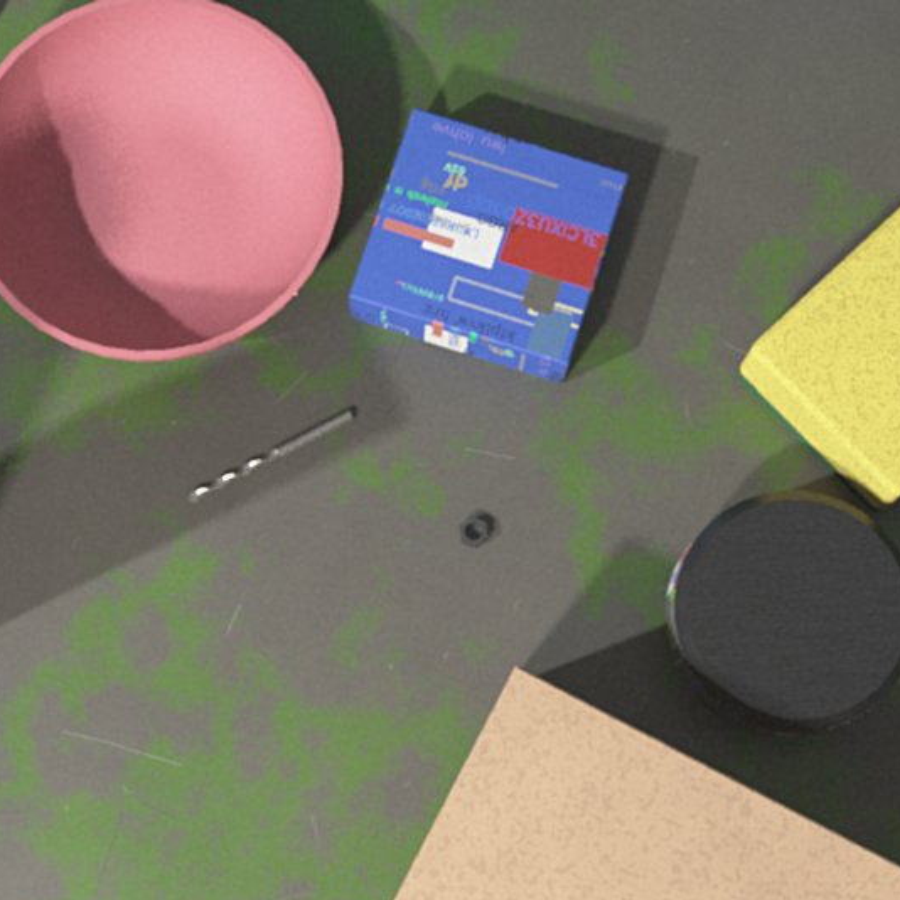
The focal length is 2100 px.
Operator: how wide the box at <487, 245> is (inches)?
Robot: 3.2 in, roughly.
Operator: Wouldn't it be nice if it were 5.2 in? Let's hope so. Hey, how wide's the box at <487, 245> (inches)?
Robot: That'd be about 3.2 in.
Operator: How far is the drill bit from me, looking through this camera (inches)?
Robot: About 30.3 in.
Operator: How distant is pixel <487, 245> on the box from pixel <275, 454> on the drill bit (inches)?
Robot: Close to 4.3 in.
